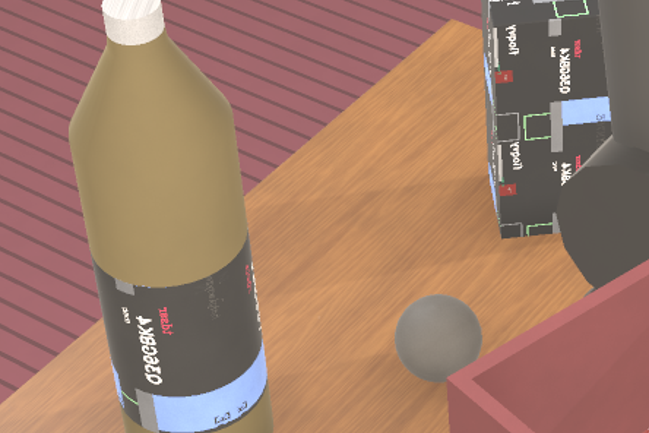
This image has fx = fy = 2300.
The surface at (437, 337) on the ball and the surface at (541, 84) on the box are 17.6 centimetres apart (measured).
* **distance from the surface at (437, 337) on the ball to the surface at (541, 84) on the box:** 17.6 centimetres
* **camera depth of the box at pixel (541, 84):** 142.2 centimetres
